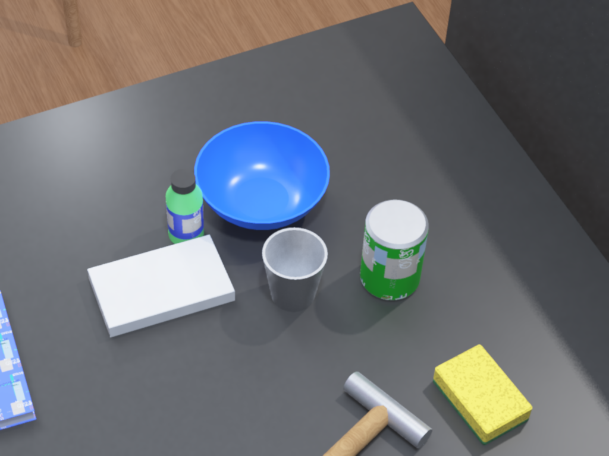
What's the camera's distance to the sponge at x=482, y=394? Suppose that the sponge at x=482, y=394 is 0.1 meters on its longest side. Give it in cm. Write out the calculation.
Physical size ≈ 10.0 cm, as given
Edge pixels: (454, 358), (510, 430)
Size in pixels = √((510 - 454)² + (430 - 358)²) = 91 px
Focal length ≈ 1360 px
Distance = focal length · physical size / size in pixels = 1360 · 10.0 / 91 = 149.5 cm
